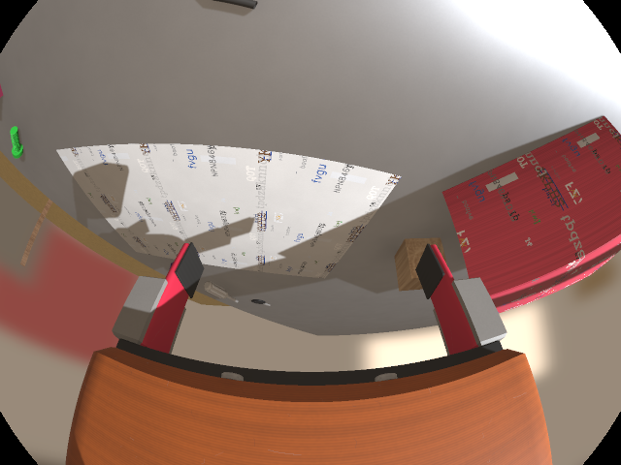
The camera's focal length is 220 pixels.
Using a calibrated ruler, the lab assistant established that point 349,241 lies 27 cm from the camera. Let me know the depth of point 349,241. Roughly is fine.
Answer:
27 cm
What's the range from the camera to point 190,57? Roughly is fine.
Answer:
9 cm
